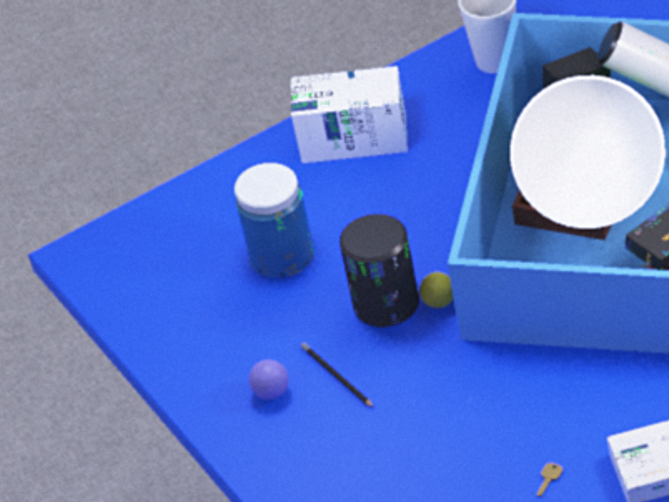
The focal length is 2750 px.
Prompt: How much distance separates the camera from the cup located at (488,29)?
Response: Around 3.21m.

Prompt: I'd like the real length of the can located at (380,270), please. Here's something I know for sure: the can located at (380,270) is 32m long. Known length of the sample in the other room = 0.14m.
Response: About 0.12m, going by the photo. Is 32m a typo?

